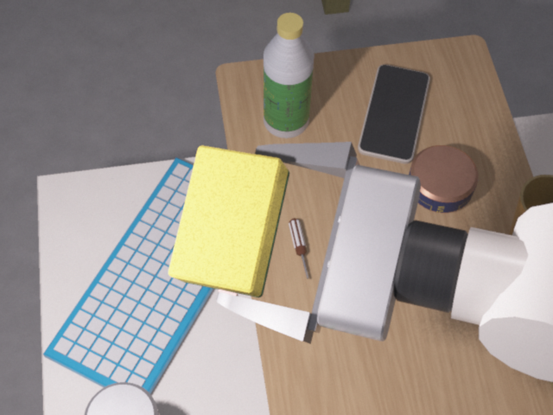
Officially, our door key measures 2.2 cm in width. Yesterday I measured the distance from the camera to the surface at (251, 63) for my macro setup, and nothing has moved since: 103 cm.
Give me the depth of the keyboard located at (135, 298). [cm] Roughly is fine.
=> 87 cm
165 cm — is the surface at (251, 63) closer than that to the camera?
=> yes
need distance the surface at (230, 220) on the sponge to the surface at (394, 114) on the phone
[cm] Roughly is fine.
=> 47 cm
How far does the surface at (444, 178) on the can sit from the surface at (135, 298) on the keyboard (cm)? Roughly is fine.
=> 34 cm
